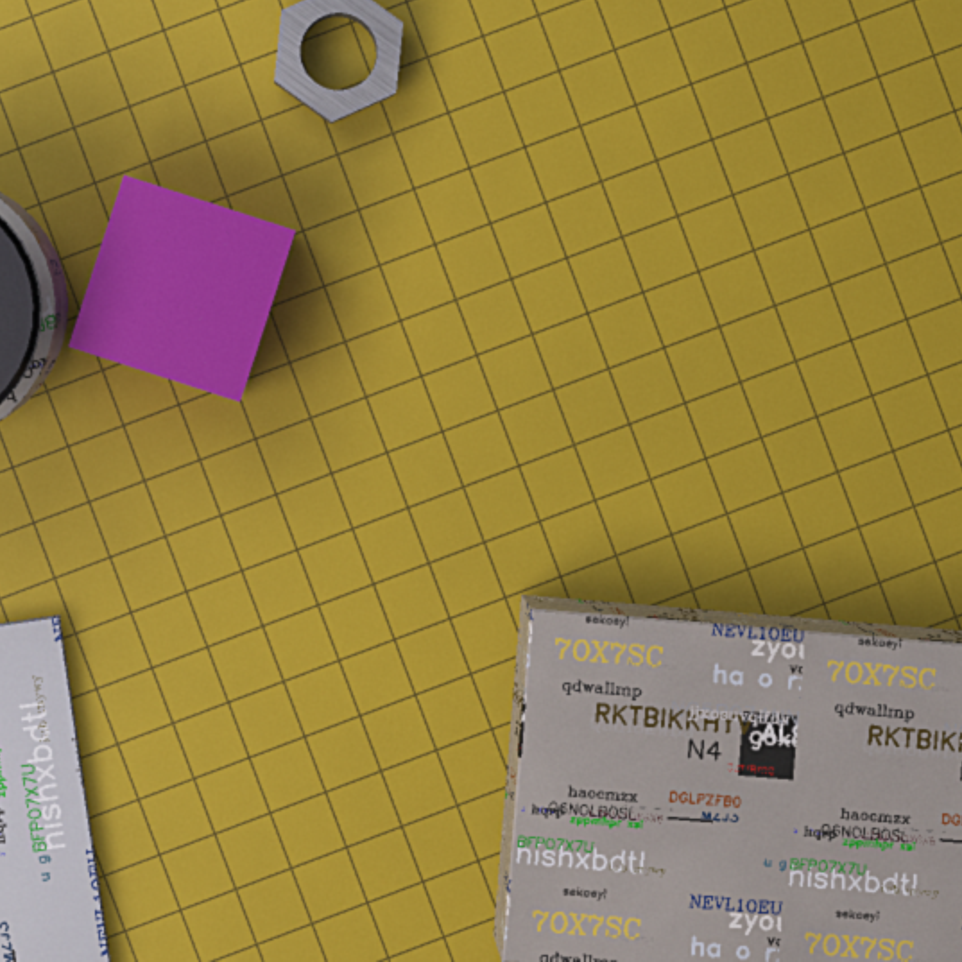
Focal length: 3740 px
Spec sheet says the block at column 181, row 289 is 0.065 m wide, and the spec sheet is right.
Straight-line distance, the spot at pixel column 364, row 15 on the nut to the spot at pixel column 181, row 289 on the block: 0.129 m.
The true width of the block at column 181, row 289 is 0.065 m.
